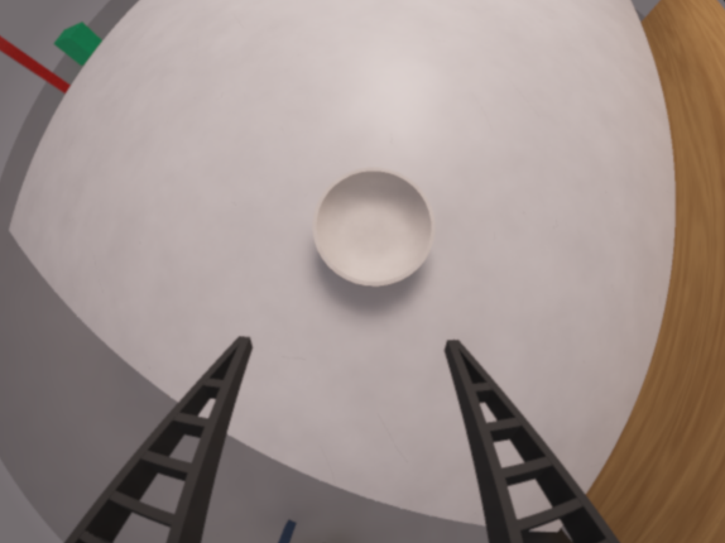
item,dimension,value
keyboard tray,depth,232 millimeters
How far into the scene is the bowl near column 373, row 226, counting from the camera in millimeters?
~232 millimeters
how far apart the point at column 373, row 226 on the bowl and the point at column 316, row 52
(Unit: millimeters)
~212 millimeters
